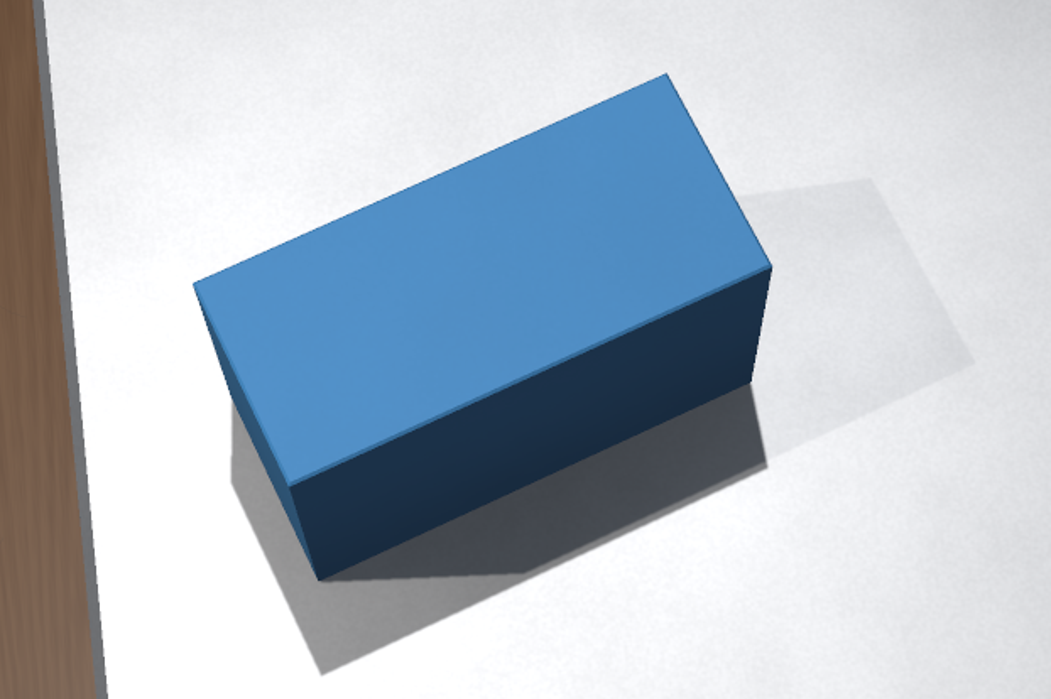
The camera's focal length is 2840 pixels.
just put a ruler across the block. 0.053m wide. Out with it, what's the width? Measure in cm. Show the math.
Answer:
Actual span = 5.3 cm (given)
So the width is 5.3 cm.
